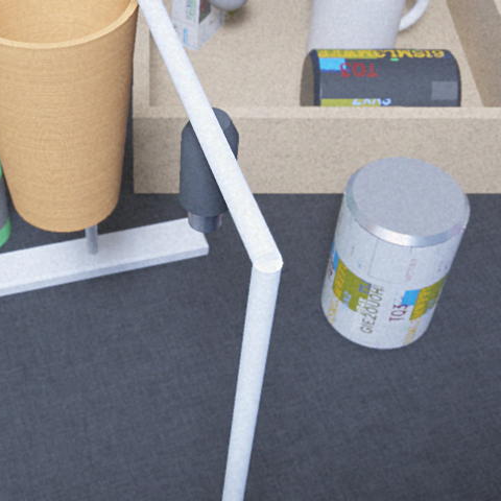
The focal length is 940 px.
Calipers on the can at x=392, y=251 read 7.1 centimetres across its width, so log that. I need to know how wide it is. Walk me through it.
Actual span ≈ 7.1 cm (from the question)
Answer: 7.1 cm
